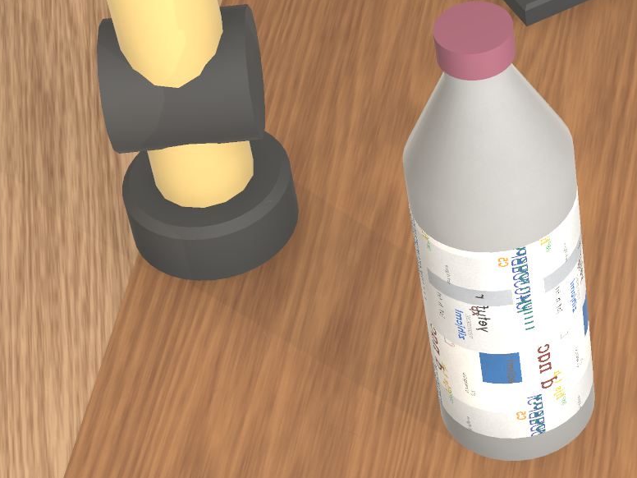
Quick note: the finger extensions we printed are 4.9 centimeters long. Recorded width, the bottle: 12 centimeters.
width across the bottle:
12 centimeters
